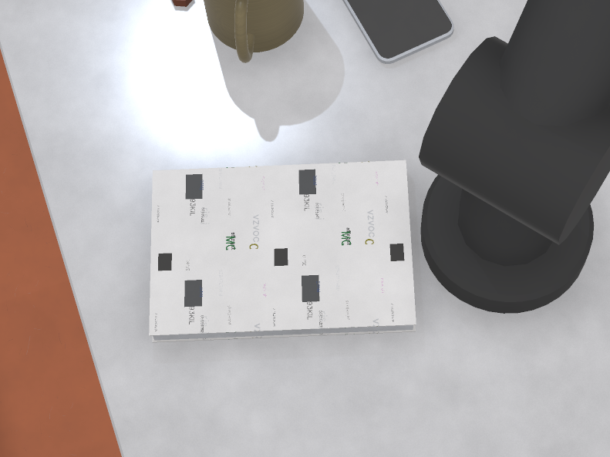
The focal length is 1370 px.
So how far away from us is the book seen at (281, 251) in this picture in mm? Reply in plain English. In camera coordinates, the book seen at (281, 251) has a depth of 1112 millimetres.
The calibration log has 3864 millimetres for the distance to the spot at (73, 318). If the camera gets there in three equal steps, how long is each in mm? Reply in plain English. That comes to 1288 millimetres.
